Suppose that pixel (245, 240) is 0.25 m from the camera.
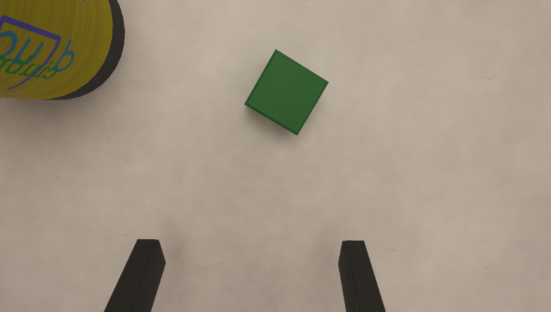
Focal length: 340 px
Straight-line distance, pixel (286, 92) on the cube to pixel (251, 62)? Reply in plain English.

0.048 m

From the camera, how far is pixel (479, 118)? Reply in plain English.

The depth is 0.25 m.

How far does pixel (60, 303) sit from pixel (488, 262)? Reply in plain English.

I get 0.327 m.

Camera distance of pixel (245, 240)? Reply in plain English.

0.25 m.

